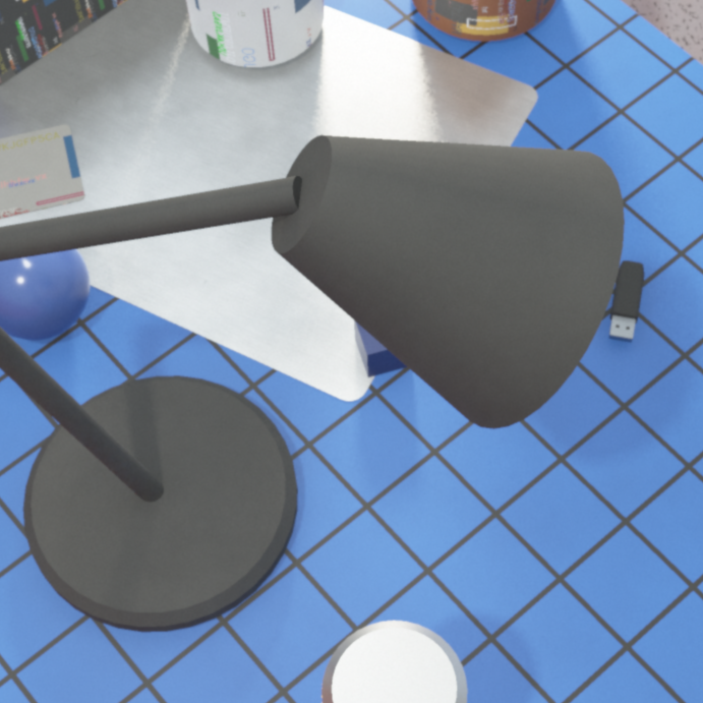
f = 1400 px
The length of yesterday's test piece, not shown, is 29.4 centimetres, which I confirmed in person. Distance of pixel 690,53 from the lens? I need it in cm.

Measured from the camera, pixel 690,53 is 118.9 centimetres away.

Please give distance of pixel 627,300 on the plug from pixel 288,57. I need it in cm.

Pixel 627,300 on the plug and pixel 288,57 are 24.5 centimetres apart.

